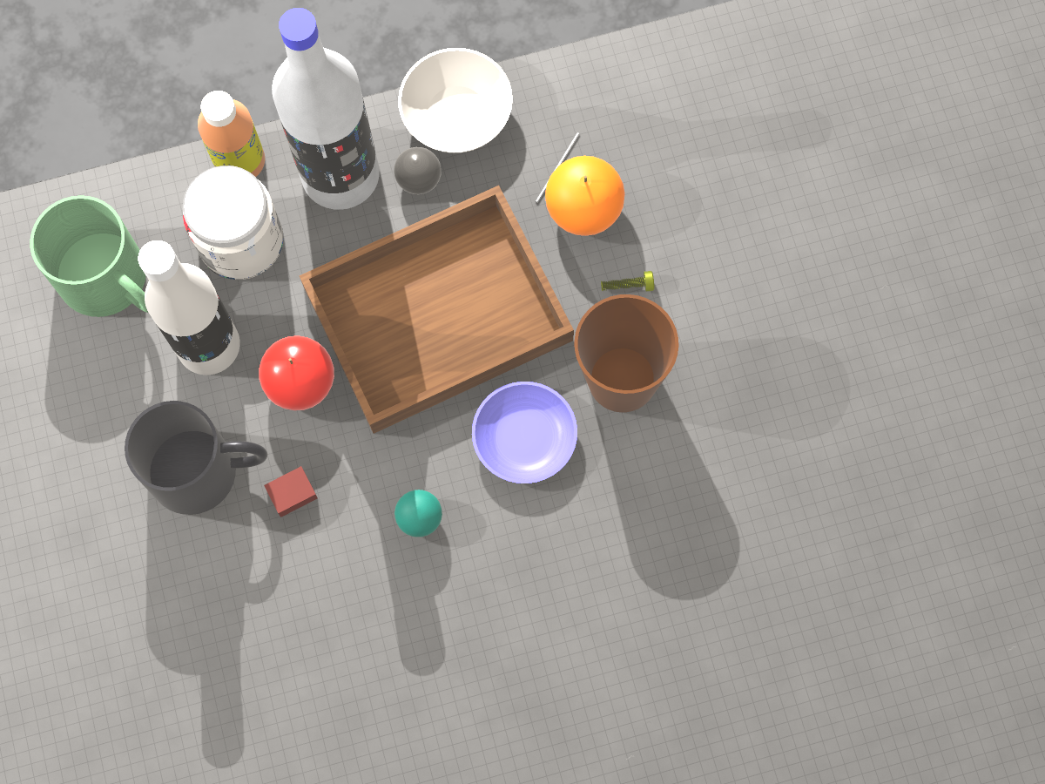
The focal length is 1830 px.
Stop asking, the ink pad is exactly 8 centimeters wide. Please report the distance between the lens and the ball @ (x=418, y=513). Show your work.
Physical size ≈ 4.2 cm
Edges: (401, 530), (435, 496)
Size in the image = sqrt((435 - 401)^2 + (530 - 496)^2) = 48 px
Depth = focal length * physical size / size in the image = 1830 * 4.2 / 48 = 160.1 cm
